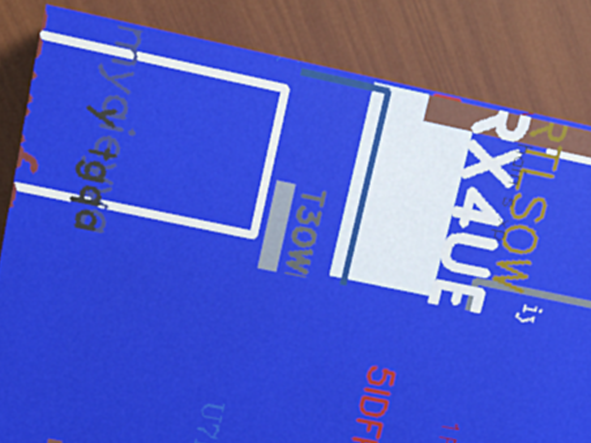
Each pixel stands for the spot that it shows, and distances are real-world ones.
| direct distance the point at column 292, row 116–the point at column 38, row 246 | 5.4 centimetres |
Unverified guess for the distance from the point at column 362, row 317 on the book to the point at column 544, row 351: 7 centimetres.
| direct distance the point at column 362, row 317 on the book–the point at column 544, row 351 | 3.7 centimetres |
